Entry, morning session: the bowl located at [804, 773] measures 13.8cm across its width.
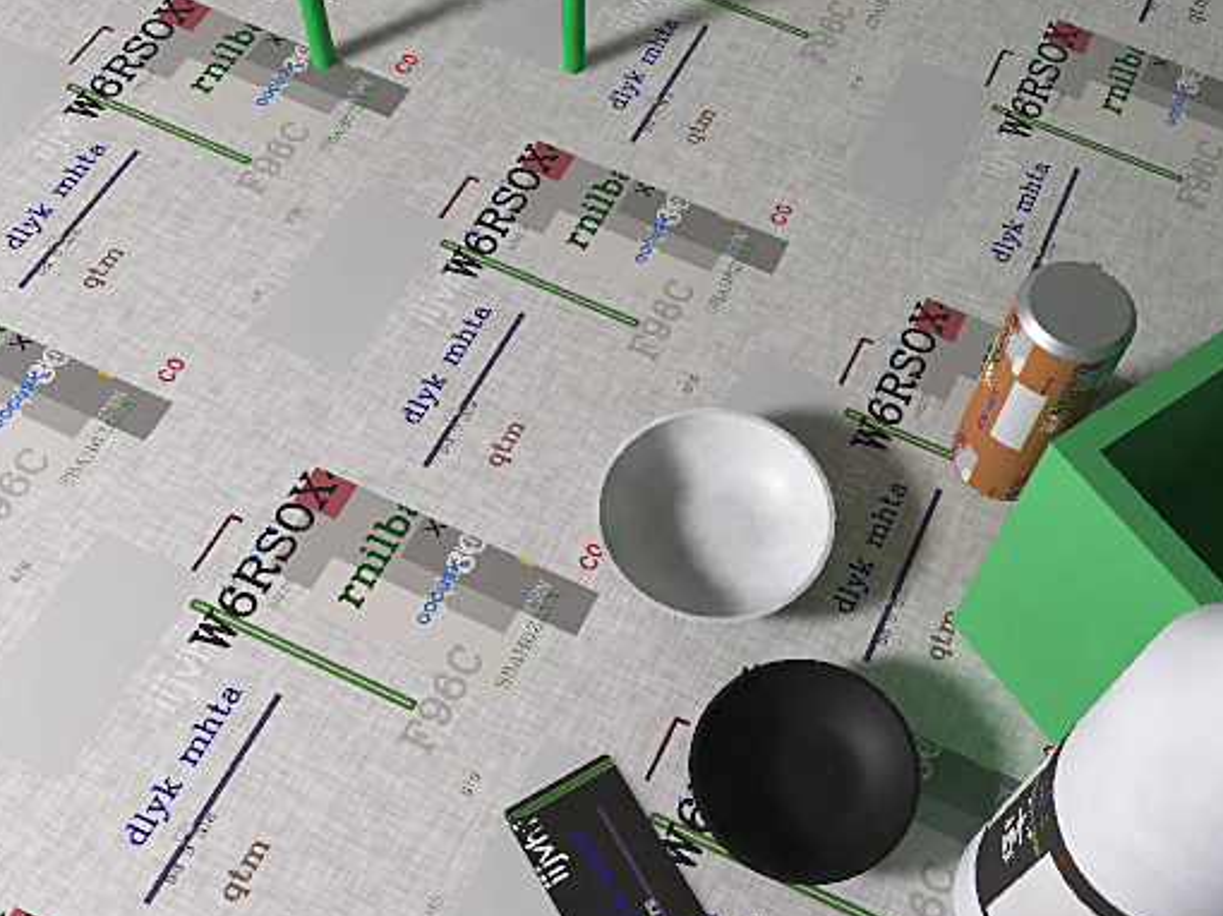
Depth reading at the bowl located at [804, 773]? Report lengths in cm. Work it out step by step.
Real span ≈ 13.8 cm (given)
Edge pixels: (689, 772), (919, 772)
Apparent span = 919 − 689 = 230 px
Focal length ≈ 1430 px
Depth = focal length × real span ÷ apparent span = 1430 × 13.8 ÷ 230 = 85.8 cm
